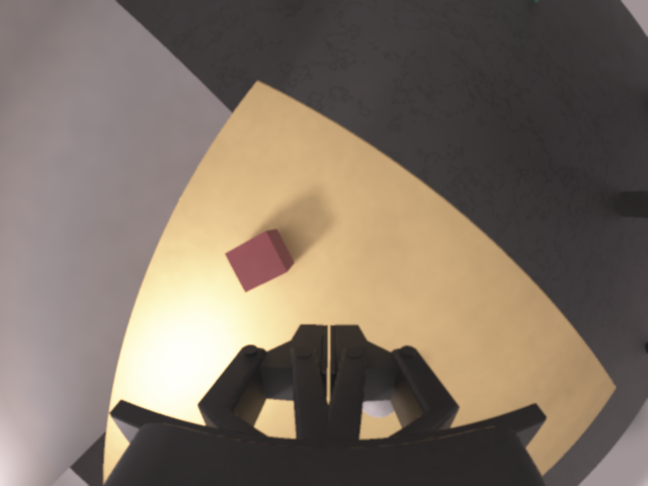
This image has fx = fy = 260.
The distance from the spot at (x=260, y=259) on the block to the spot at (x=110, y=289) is 58.5 centimeters.
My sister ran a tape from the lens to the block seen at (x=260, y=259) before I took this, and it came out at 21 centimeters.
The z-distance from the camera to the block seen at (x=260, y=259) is 21 centimeters.
